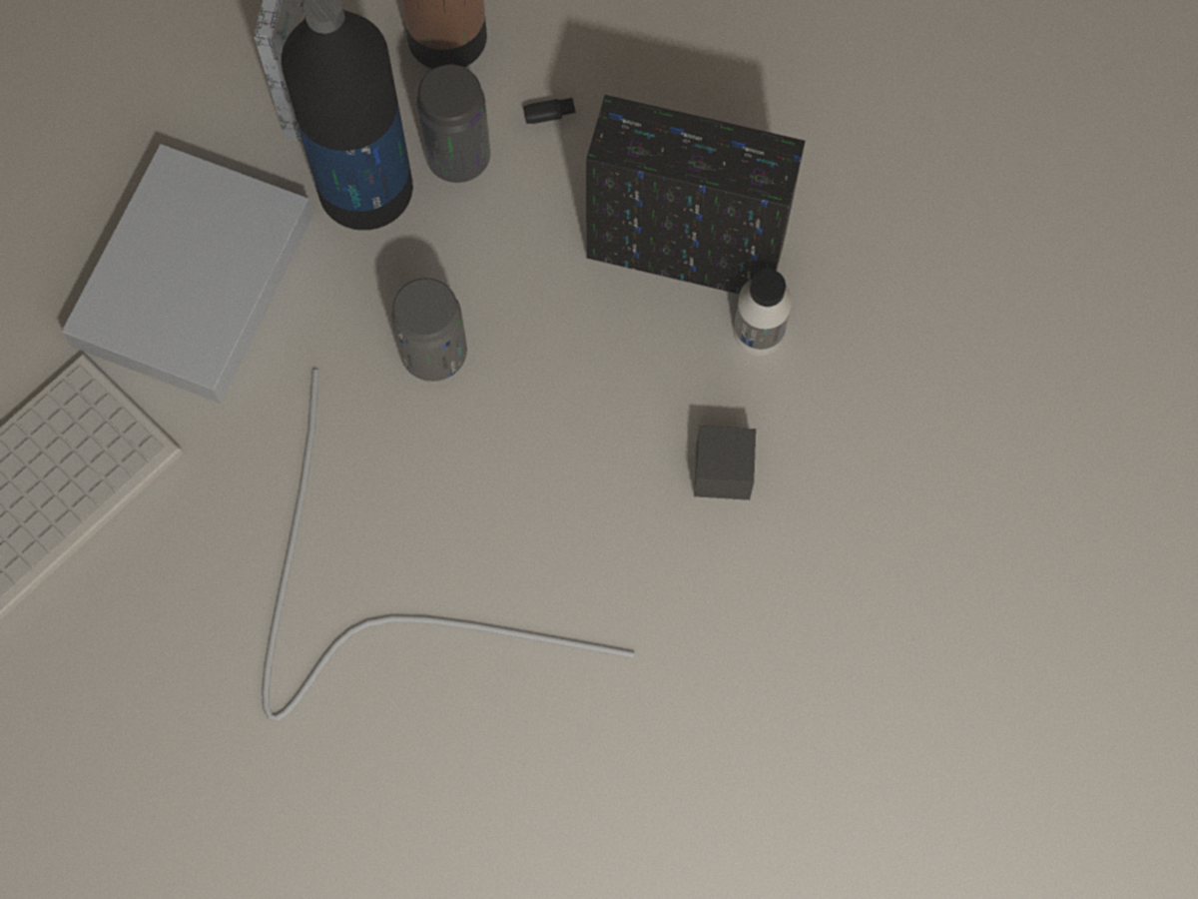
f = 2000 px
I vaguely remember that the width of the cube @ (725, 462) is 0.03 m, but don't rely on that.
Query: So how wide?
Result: 0.05 m
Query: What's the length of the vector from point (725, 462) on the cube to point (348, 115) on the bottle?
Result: 0.43 m
